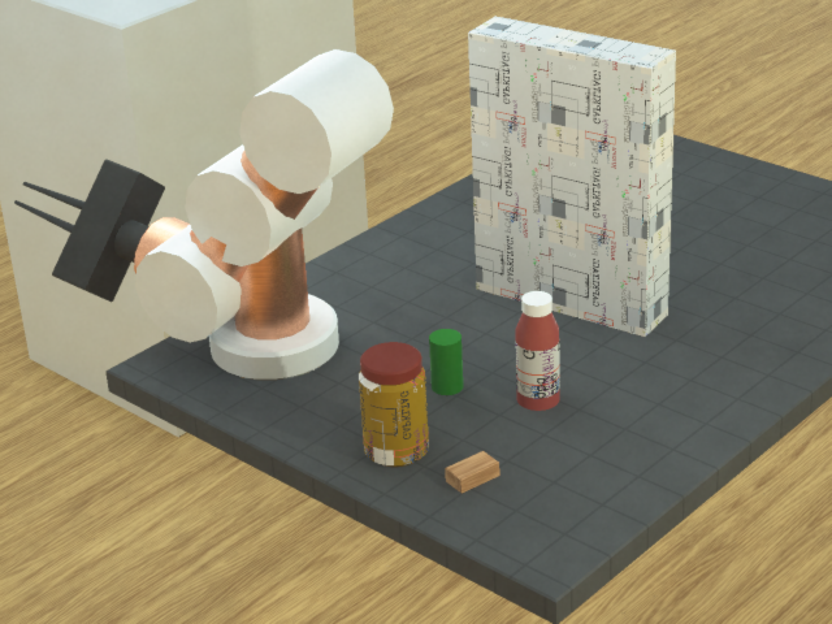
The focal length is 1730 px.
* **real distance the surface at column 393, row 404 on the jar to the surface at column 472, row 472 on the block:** 0.1 m.
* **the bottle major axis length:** 0.13 m.
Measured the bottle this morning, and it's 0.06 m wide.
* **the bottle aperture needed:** 0.06 m.
